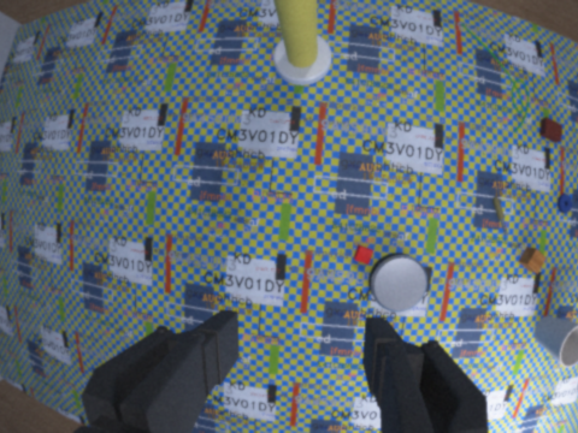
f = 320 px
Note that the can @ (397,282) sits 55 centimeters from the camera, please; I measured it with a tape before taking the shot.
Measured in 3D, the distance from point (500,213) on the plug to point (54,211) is 106.1 centimeters.
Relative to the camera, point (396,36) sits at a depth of 58.2 centimeters.
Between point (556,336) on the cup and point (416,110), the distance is 58.4 centimeters.
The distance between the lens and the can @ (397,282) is 55 centimeters.
